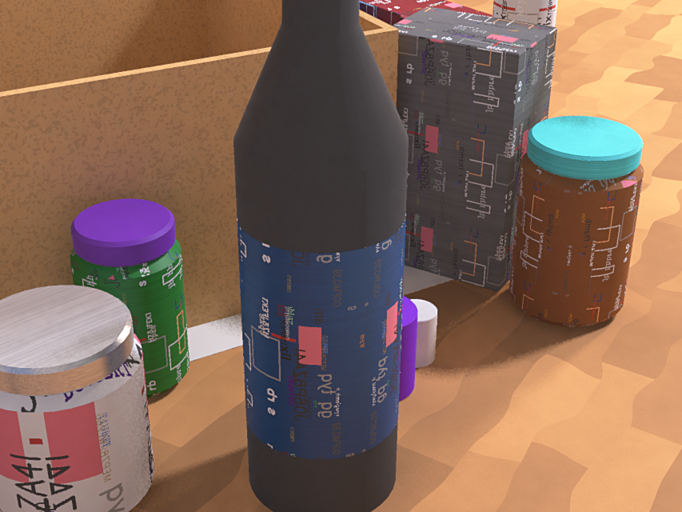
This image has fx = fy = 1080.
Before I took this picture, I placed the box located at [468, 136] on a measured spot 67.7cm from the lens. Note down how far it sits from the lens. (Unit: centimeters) 67.7cm
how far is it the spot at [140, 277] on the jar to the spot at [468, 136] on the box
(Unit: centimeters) 23.2cm
